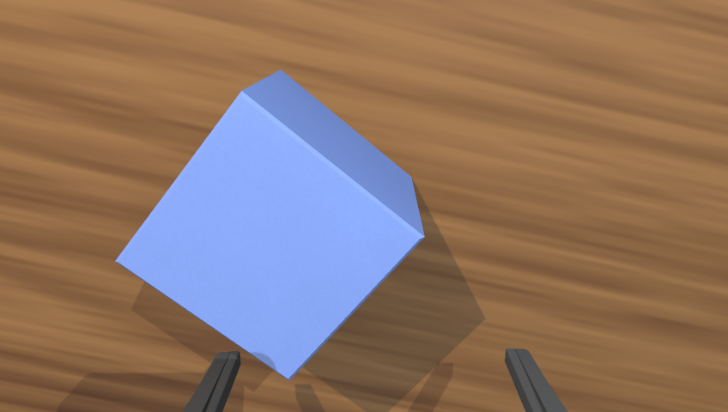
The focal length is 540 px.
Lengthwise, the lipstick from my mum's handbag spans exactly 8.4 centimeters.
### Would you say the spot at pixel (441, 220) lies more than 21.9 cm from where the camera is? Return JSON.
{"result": false}

